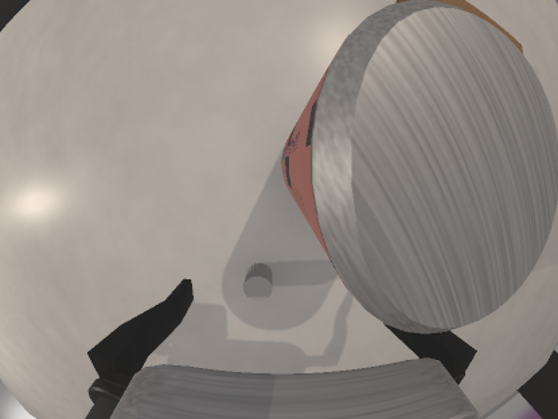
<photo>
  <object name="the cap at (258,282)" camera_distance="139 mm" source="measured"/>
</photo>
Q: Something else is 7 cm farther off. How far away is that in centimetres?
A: 20.9
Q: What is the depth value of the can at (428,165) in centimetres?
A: 2.7
